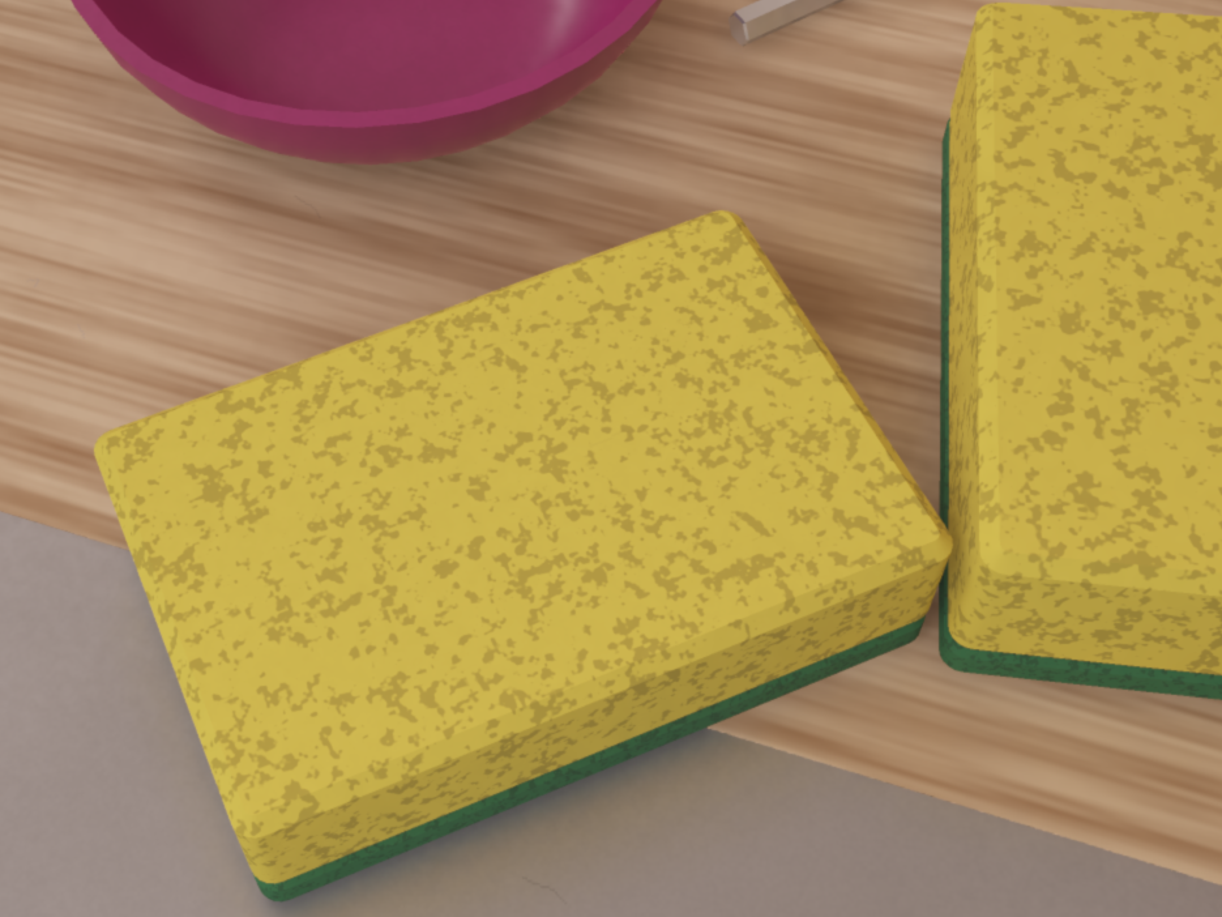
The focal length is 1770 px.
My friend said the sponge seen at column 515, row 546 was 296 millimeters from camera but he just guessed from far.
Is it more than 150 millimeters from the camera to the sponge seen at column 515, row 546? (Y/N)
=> Y.
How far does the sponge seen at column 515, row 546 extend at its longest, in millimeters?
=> 95
